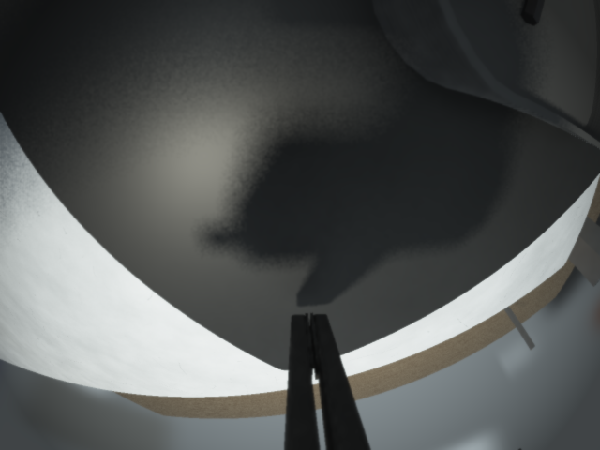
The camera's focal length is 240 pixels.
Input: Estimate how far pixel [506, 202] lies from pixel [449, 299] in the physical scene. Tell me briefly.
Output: I get 0.082 meters.
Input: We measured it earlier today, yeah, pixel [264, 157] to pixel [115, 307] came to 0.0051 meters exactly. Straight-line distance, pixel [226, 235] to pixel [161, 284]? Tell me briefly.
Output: Just about 0.05 meters.
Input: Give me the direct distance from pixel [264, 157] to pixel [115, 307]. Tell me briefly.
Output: It looks closer to 0.136 meters, so I'd double-check that 0.0051 meters.
